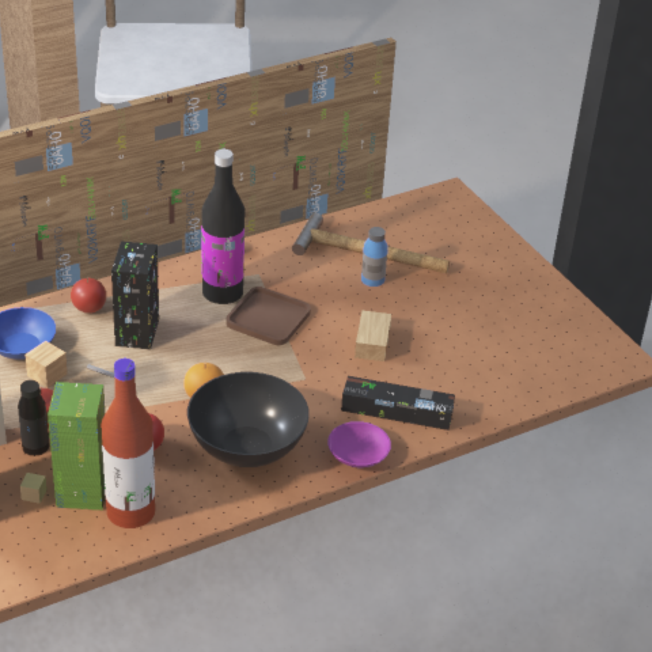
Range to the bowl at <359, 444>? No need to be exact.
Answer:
8 ft.
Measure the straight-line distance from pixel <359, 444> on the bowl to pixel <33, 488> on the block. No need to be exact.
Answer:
2 ft.
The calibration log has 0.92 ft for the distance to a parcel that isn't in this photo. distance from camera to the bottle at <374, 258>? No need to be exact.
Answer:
9 ft.
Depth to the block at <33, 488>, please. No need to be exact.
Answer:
8 ft.
